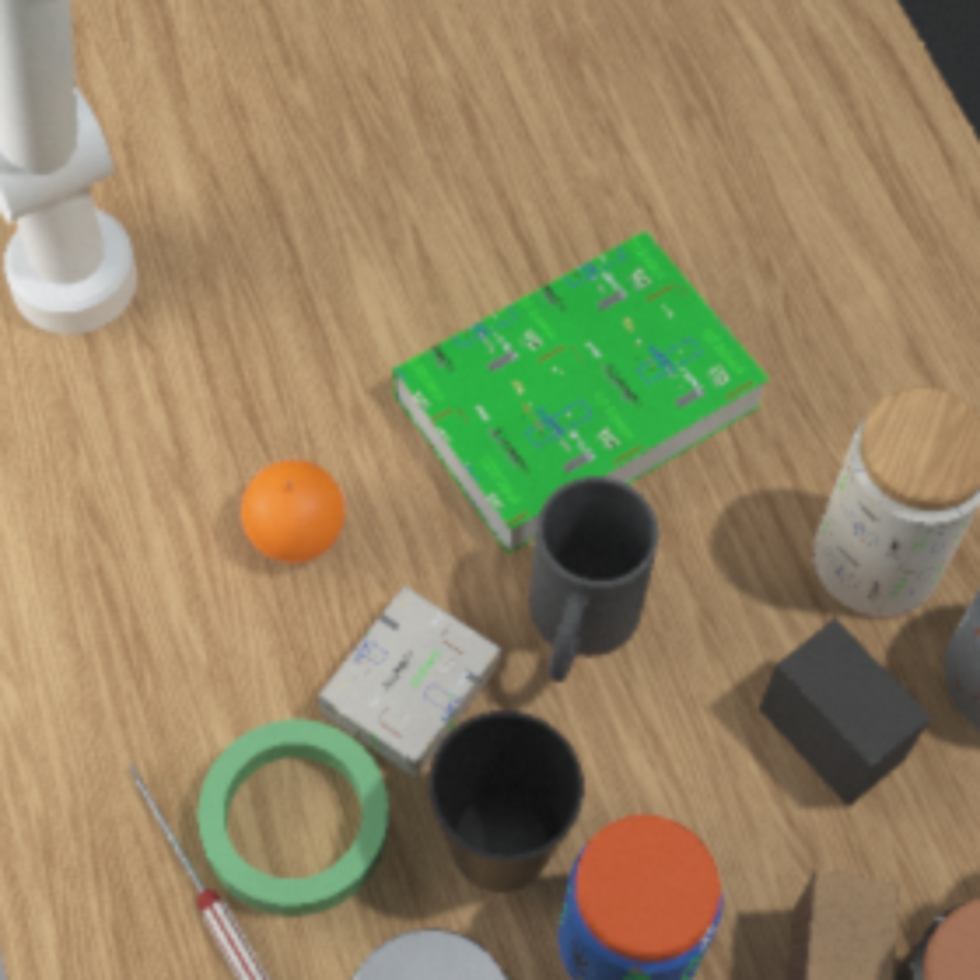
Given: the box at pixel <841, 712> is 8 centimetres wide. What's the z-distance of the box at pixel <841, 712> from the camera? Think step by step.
Physical span ≈ 8.0 cm (as stated)
Opposite edges: (787, 654), (893, 766)
Span in the image = √((893 - 787)² + (766 - 654)²) = 154 px
Focal length ≈ 2050 px
Distance = focal length · physical span / span in the image = 2050 · 8.0 / 154 = 106.5 cm
